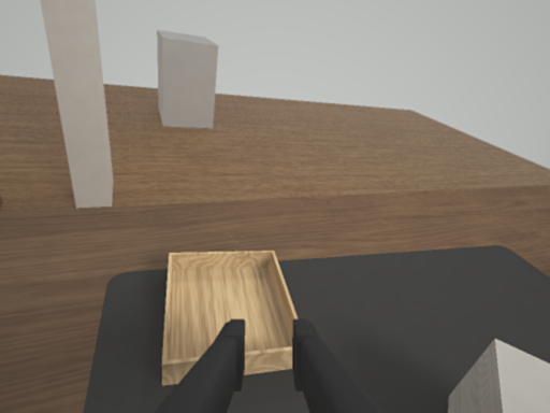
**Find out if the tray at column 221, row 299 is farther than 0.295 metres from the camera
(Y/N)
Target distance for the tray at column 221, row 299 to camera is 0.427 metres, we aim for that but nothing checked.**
N

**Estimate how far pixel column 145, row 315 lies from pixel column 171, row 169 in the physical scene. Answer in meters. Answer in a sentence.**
They're about 2.148 metres apart.

